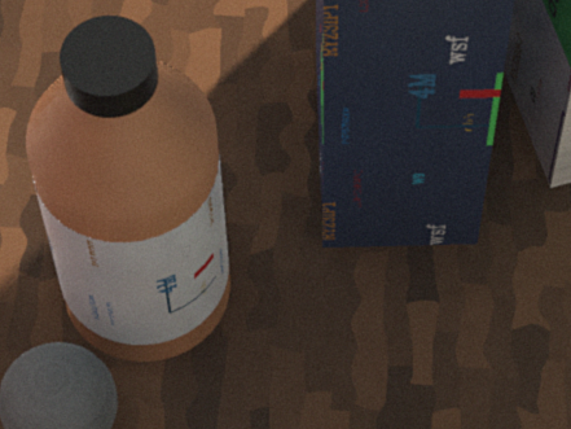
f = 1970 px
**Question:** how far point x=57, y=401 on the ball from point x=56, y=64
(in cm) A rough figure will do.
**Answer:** roughly 17 centimetres

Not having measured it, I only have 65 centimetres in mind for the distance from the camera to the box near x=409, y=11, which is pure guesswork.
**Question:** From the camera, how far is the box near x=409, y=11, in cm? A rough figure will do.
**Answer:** roughly 63 centimetres

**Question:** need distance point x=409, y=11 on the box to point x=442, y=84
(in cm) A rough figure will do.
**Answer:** roughly 5 centimetres

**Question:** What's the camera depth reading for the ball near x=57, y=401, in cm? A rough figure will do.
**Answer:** roughly 69 centimetres

